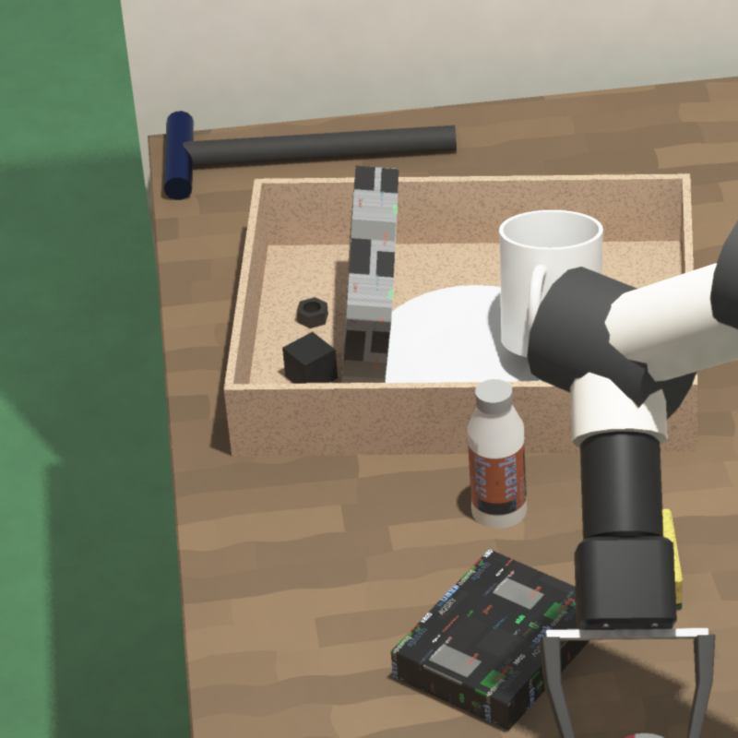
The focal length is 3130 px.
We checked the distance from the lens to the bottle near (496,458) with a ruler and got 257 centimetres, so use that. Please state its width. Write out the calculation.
Depth = 257.0 cm, as given
Endpoints: (469, 454), (524, 452)
Size in the image = sqrt((524 - 469)**2 + (454 - 452)**2) = 55 px
True size = depth * size in the image / focal length = 257.0 * 55 / 3130 = 4.5 cm
